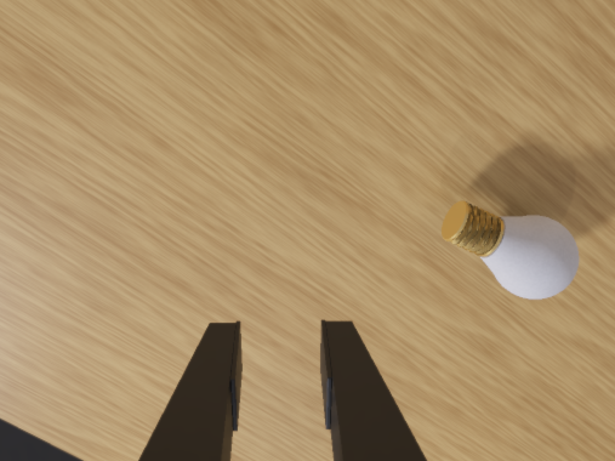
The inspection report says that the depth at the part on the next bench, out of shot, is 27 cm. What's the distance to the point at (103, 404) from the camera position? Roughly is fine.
24 cm.
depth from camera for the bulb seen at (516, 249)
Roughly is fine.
19 cm.
